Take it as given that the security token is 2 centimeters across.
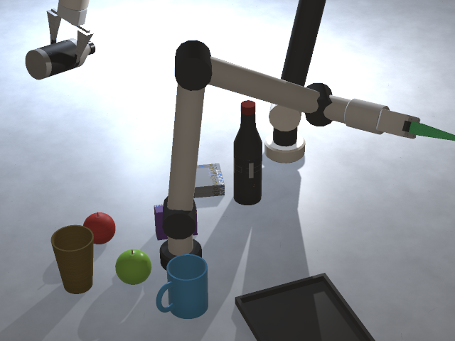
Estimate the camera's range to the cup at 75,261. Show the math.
Real size ≈ 6.5 cm
Opposite edges: (56, 259), (92, 259)
Apparent size = 92 - 56 = 36 px
Focal length ≈ 910 px
Distance from the camera = focal length * real size / apparent size = 910 * 6.5 / 36 = 164.3 cm
